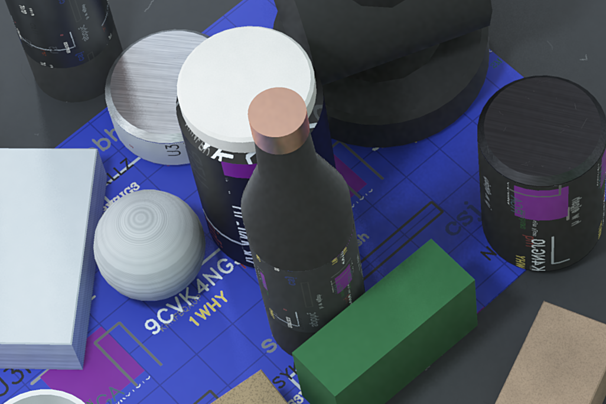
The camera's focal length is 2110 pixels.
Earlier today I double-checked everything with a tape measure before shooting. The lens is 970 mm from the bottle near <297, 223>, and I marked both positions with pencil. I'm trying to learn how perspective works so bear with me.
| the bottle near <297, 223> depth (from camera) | 970 mm |
